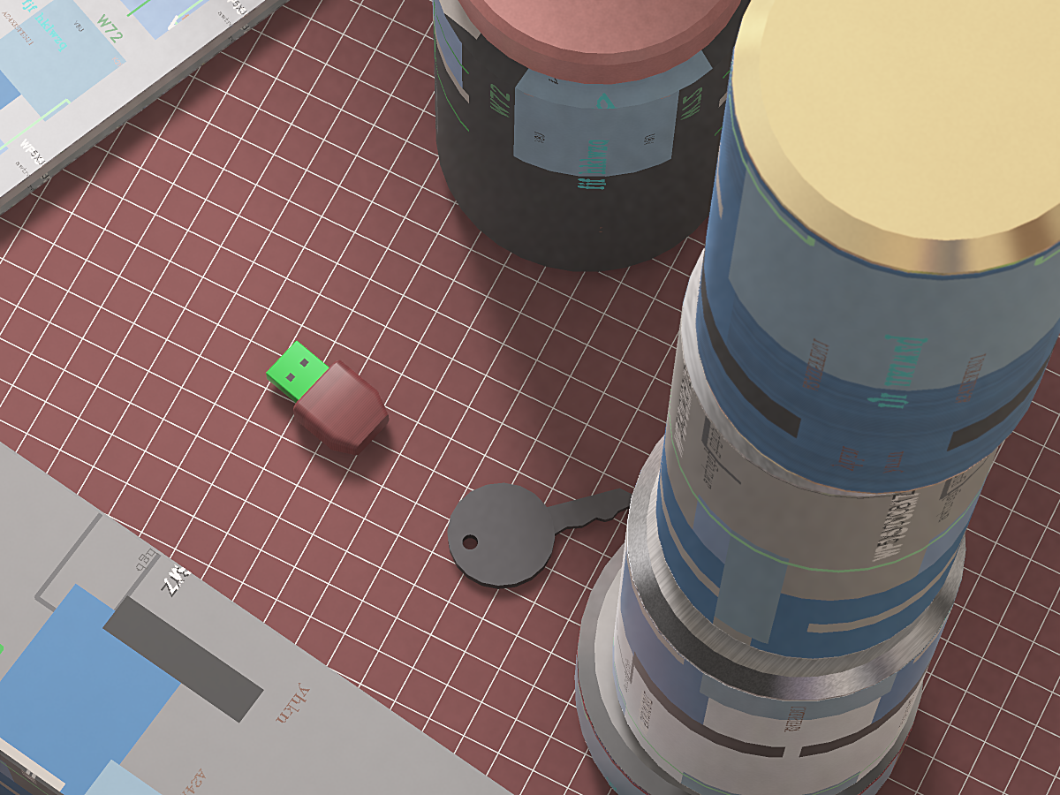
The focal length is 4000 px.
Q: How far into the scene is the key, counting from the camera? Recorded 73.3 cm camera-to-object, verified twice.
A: 73.3 cm from the camera.
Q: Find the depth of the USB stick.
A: 73.6 cm.
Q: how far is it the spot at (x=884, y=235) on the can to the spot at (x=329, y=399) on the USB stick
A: I get 29.2 cm.
